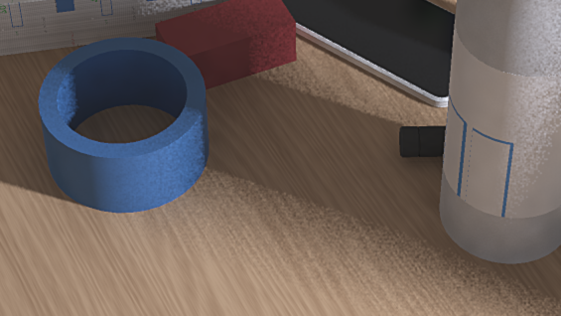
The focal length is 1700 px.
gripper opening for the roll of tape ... 9 cm
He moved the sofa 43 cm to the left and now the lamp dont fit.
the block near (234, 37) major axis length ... 7 cm
